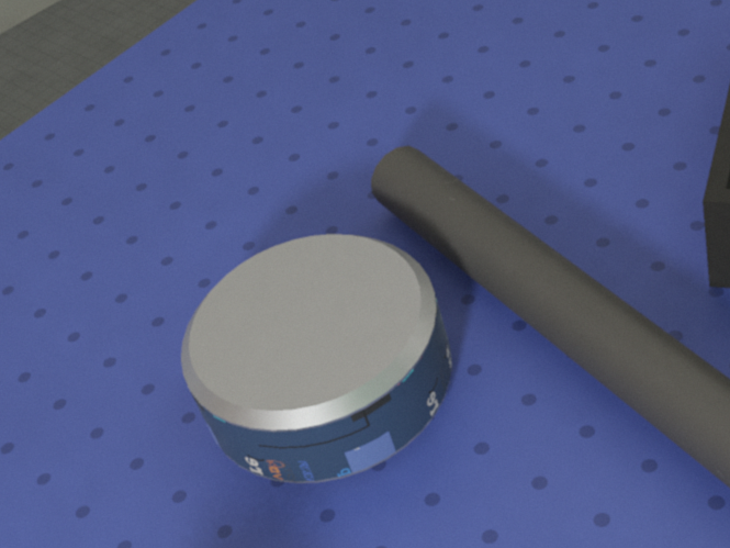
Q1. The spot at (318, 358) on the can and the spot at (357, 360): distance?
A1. I get 0.5 inches.

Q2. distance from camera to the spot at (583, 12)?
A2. That's 22.2 inches.

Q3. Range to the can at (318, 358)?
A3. It's roughly 15.9 inches from the lens.

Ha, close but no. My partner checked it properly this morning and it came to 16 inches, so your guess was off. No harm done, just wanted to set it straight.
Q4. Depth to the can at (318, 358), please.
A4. No need to estimate: it's 16 inches.

